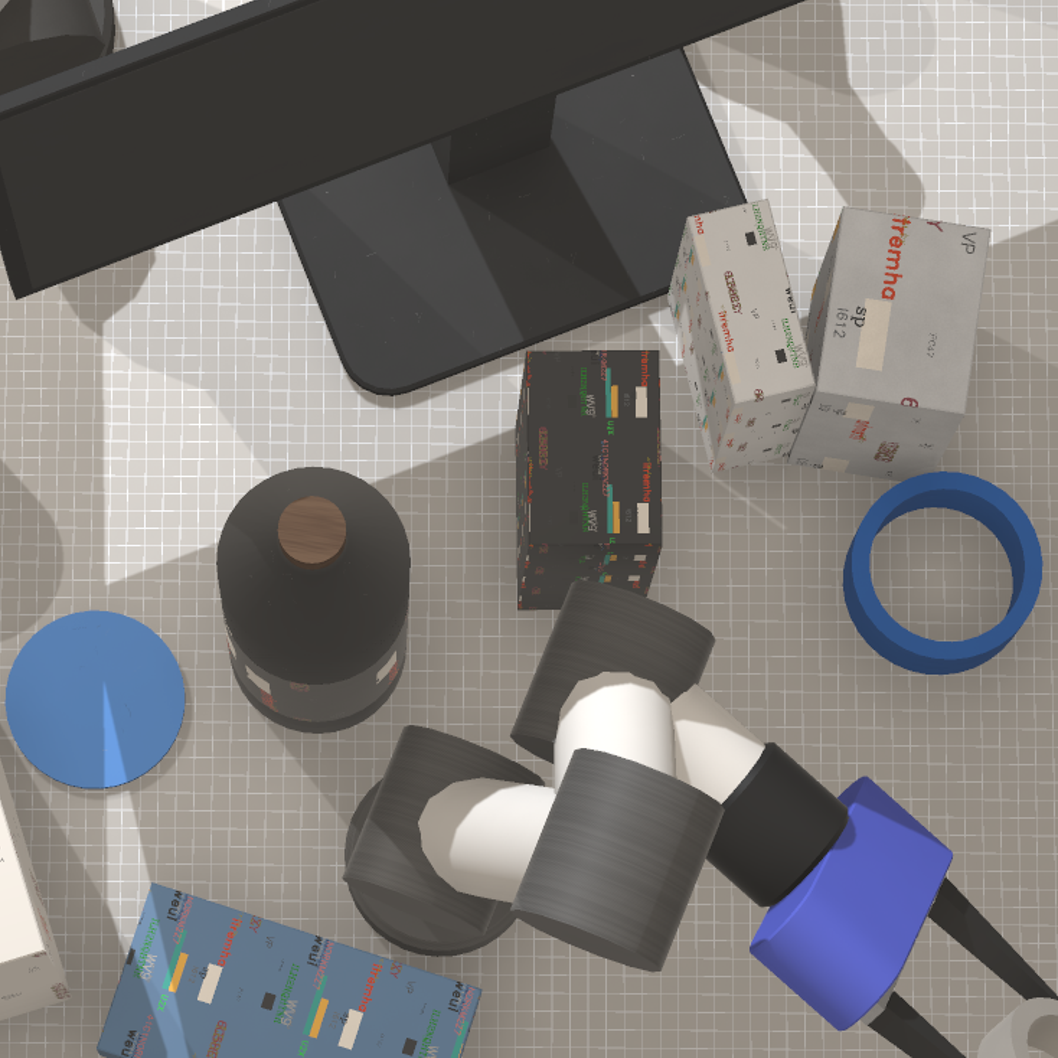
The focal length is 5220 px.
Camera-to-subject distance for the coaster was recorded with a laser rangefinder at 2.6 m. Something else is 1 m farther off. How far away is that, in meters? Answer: 3.6 m.
